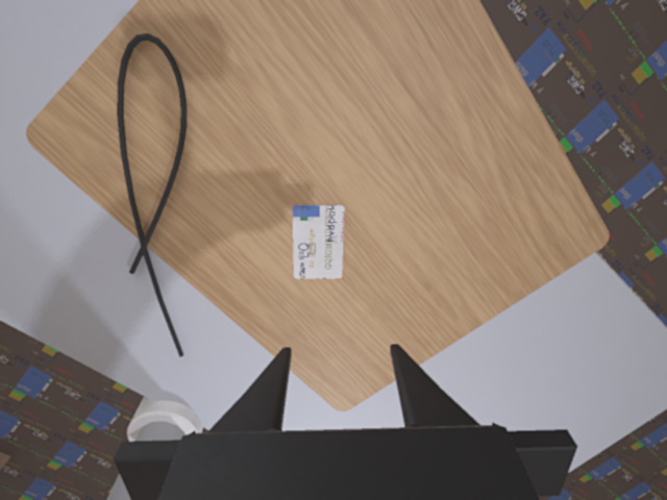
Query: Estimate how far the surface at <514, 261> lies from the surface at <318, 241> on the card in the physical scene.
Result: 22.5cm
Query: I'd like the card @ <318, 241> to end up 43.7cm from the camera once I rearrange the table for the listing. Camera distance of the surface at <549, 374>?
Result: 51.9cm
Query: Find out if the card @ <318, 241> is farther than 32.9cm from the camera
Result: yes
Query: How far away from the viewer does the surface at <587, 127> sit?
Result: 127.9cm
